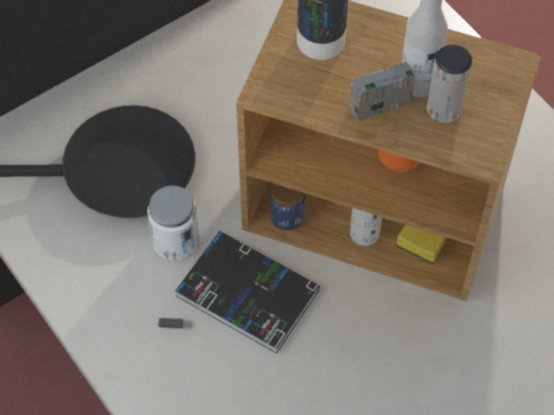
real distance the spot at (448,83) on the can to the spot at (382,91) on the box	0.1 m
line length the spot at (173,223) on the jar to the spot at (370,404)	0.45 m
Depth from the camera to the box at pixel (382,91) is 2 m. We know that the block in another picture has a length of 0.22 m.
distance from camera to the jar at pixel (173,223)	2.27 m
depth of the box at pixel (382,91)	2 m
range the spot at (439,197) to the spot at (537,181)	0.34 m
